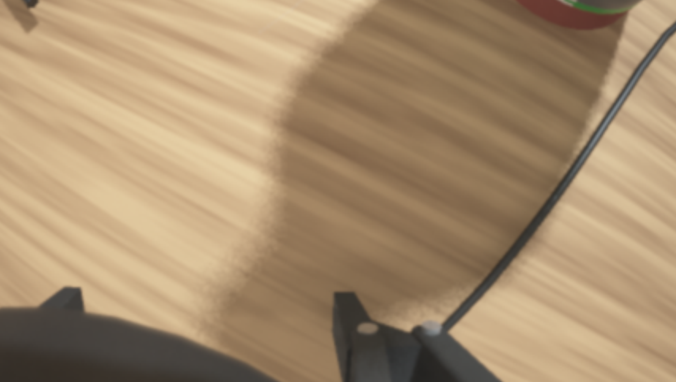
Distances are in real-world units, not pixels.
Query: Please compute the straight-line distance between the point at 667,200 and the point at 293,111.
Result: 0.132 m
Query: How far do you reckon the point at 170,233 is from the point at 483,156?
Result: 0.1 m
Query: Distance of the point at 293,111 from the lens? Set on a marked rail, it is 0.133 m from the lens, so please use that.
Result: 0.133 m
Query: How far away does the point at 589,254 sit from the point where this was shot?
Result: 0.128 m
